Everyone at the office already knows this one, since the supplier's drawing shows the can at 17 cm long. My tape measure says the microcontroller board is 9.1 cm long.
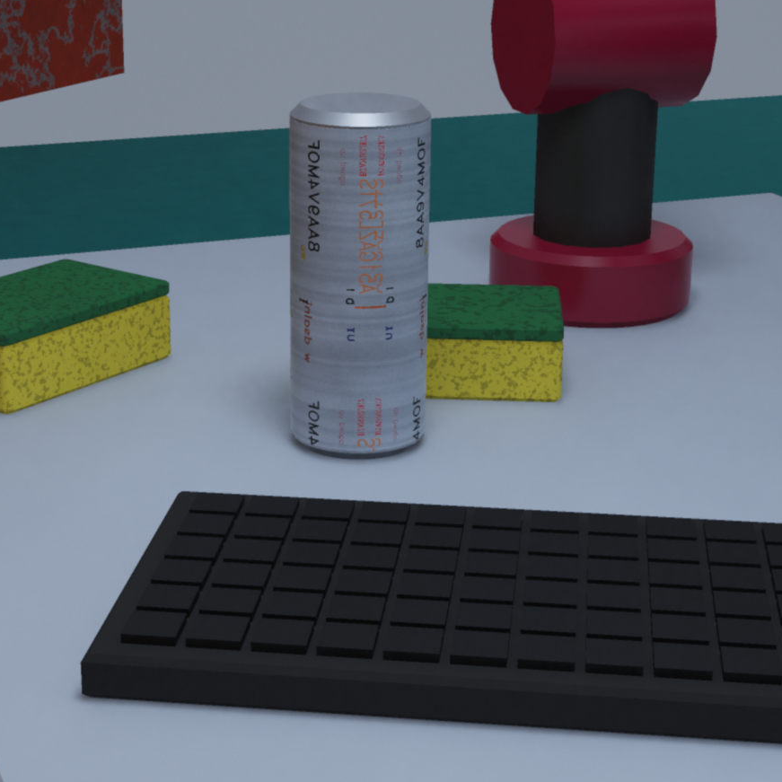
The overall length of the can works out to 17 cm.
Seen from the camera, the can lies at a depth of 85.2 cm.
